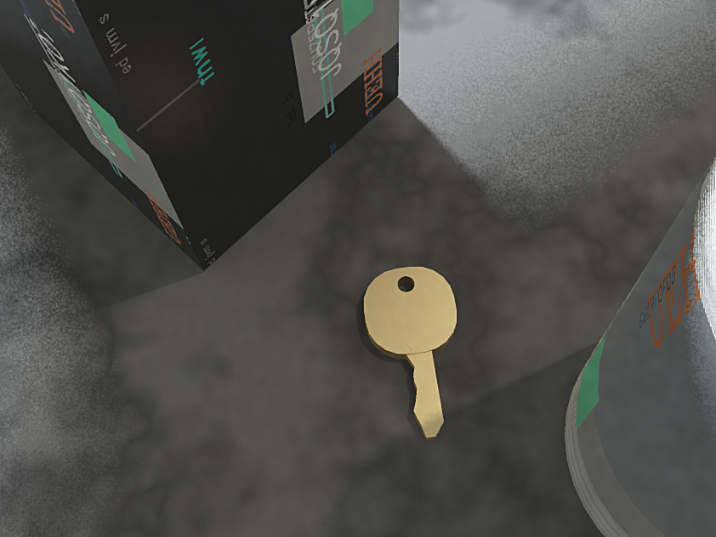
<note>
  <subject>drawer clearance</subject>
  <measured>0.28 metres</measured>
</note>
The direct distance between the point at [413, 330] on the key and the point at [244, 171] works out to 0.05 metres.
